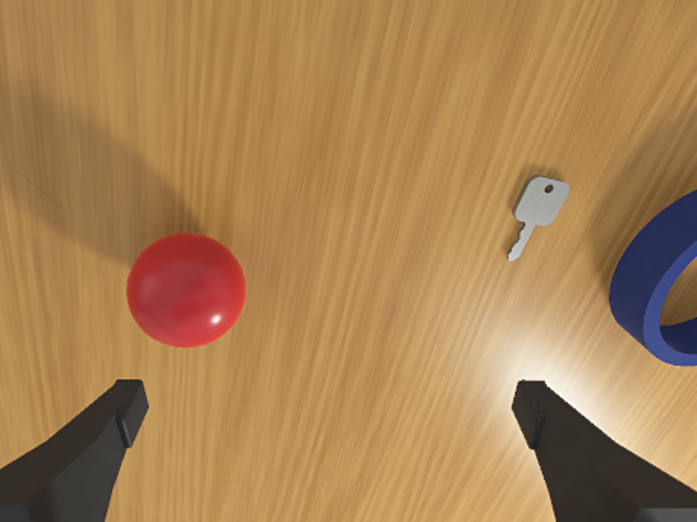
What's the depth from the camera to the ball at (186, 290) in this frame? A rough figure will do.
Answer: roughly 15cm
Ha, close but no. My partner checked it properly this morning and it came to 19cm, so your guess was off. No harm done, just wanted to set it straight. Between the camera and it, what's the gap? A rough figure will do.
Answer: 19cm
